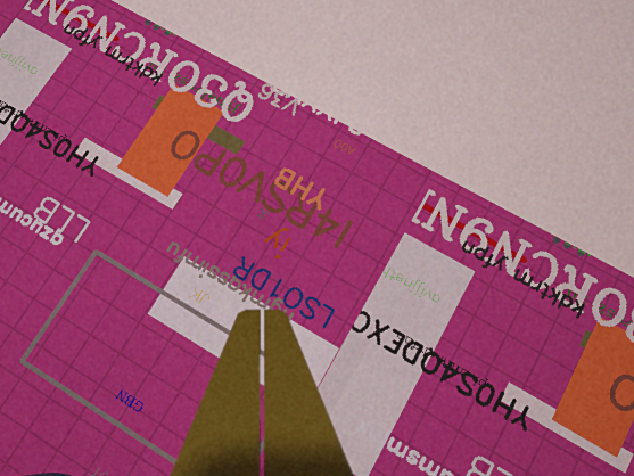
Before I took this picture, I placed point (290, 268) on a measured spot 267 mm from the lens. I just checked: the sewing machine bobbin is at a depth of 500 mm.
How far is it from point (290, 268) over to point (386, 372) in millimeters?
68 mm
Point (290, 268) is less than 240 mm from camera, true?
No
